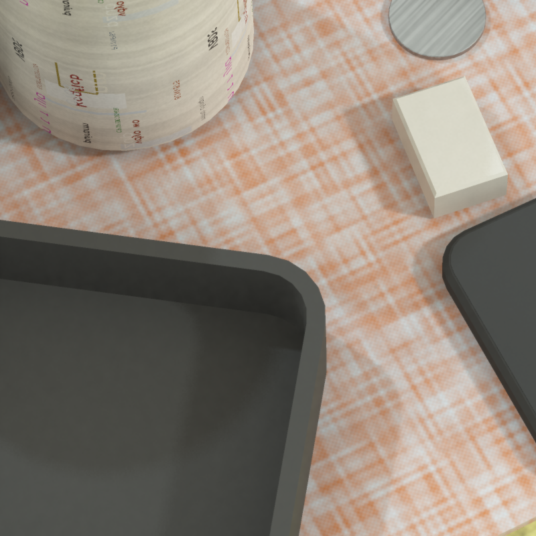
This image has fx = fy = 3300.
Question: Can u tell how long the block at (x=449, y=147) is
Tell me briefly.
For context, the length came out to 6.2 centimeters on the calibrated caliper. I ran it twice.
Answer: 6.2 centimeters end to end.

